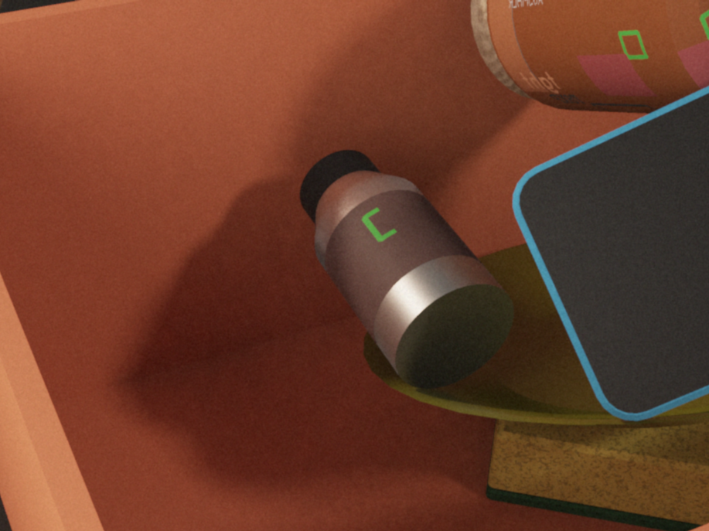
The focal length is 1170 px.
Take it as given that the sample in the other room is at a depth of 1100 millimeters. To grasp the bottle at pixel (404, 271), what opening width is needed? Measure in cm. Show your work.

Depth ≈ 37.7 cm
Edge pixels: (348, 302), (449, 226)
Size in the image = sqrt((449 - 348)^2 + (302 - 226)^2) = 126 px
Actual size = depth * size in the image / focal length = 37.7 * 126 / 1170 = 4.1 cm
